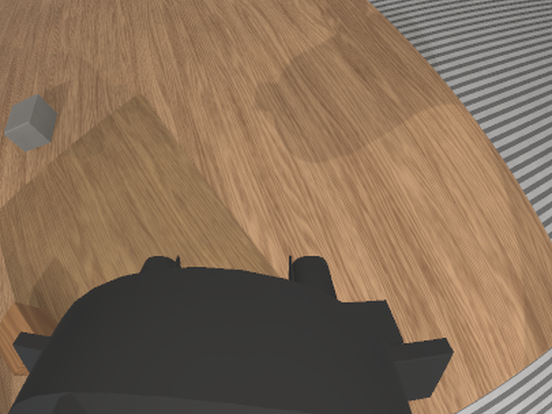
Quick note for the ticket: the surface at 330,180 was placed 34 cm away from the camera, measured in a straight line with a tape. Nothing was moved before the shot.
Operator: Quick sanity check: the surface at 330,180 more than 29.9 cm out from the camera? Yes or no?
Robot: Yes.
